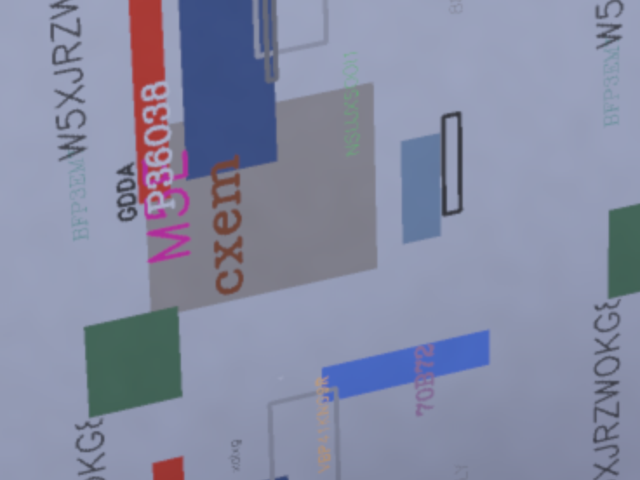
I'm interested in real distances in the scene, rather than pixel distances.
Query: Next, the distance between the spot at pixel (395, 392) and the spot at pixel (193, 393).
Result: Around 2.4 cm
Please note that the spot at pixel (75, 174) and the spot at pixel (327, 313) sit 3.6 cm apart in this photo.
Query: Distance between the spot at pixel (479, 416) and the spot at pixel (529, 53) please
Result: Around 4.4 cm
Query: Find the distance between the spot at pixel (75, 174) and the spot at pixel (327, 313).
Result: 3.6 cm
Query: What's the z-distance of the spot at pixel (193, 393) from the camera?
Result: Around 48 cm
